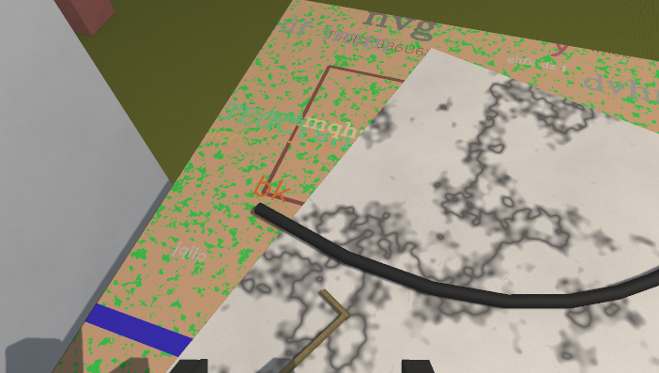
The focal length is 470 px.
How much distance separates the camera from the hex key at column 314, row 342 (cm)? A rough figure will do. 21cm from the camera.
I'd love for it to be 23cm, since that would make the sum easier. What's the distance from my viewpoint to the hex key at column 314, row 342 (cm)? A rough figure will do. It's about 21cm away.
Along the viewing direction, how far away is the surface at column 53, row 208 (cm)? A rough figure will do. 54cm.
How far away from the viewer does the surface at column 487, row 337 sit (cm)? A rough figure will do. 21cm.
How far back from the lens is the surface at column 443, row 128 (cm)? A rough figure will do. Depth: 27cm.
